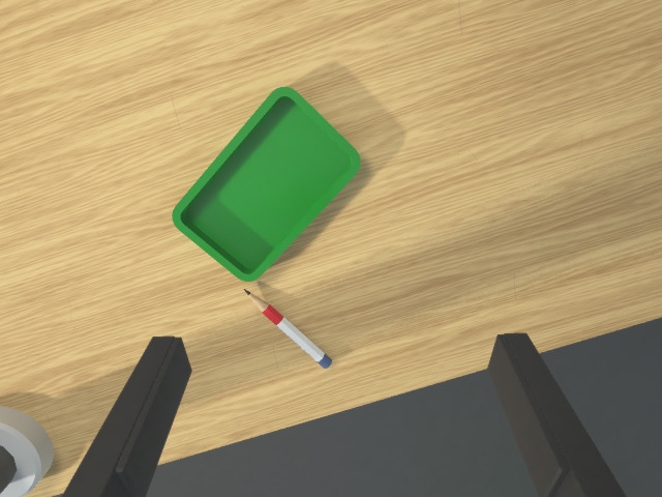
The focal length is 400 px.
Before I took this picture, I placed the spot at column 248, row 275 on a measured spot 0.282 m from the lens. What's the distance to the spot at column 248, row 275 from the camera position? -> 0.282 m
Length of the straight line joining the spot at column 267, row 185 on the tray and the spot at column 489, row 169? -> Approximately 0.158 m
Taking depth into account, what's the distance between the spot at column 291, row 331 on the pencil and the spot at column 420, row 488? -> Approximately 1.347 m
